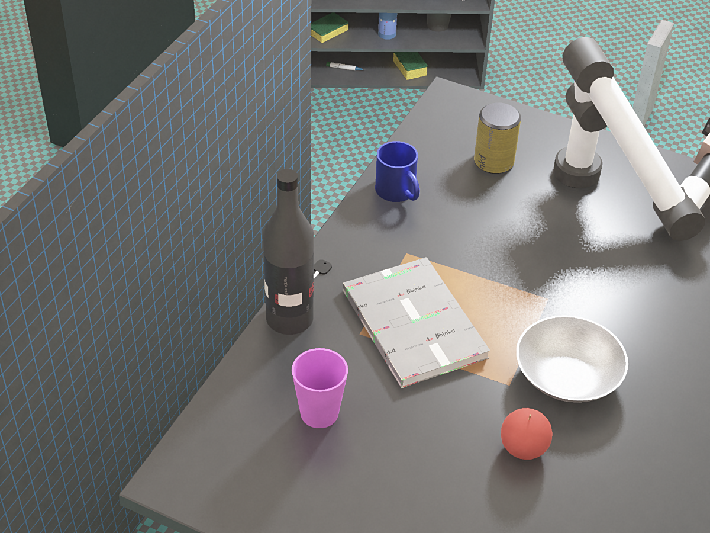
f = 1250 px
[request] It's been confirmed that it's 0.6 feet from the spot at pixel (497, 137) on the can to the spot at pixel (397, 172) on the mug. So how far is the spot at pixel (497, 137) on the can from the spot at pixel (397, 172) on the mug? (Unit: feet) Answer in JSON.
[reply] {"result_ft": 0.6}
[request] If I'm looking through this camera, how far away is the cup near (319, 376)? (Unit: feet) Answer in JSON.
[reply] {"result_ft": 5.8}
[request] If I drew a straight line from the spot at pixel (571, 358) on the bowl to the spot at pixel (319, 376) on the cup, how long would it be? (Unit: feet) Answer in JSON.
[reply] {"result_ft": 1.2}
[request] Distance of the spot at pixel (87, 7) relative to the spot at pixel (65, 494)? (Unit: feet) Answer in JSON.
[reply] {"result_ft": 4.4}
